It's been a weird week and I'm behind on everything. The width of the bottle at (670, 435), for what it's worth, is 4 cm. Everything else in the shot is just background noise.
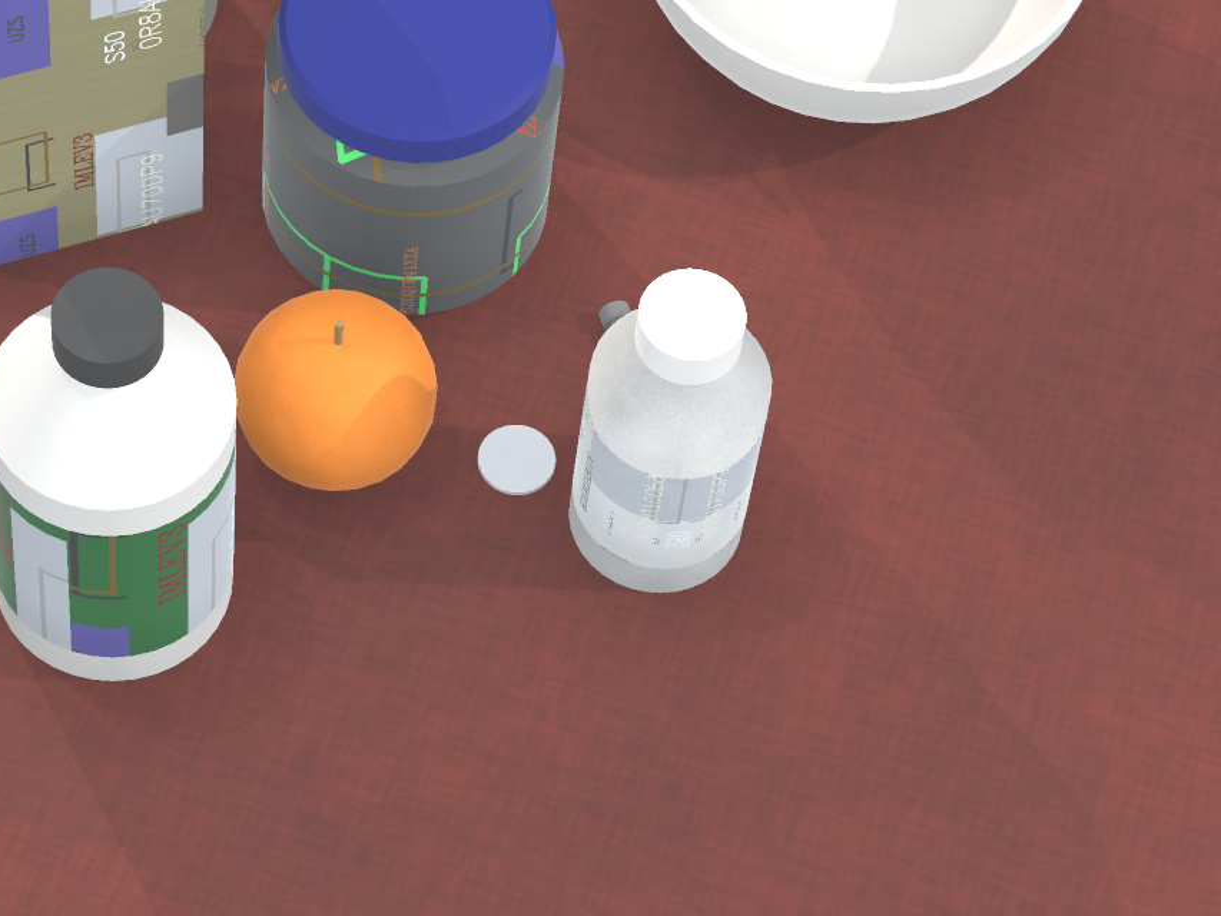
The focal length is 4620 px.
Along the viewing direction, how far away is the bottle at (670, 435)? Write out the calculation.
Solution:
Real size: about 4.0 cm (given)
Endpoints: (583, 412), (759, 447)
Size in pixels = sqrt((759 - 583)^2 + (447 - 412)^2) = 179 px
Distance = focal length * real size / size in pixels = 4620 * 4.0 / 179 = 103.2 cm
